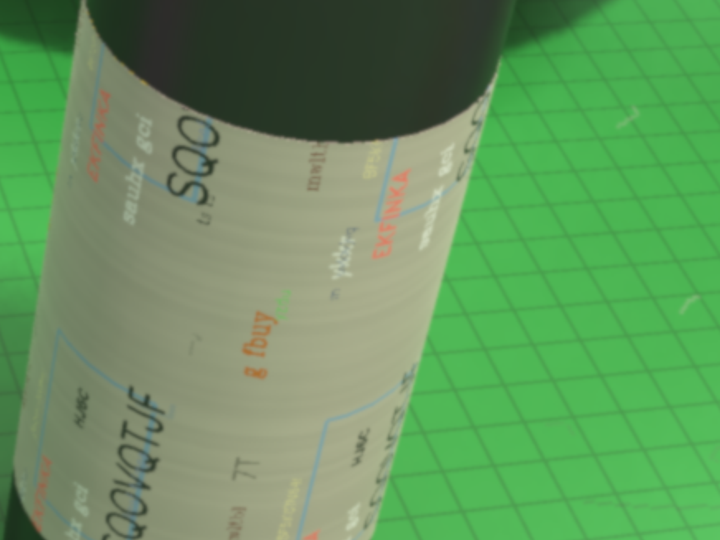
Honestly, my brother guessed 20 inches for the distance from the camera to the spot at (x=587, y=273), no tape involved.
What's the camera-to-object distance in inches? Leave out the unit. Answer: 17.1
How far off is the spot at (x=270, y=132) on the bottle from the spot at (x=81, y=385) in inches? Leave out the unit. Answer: 2
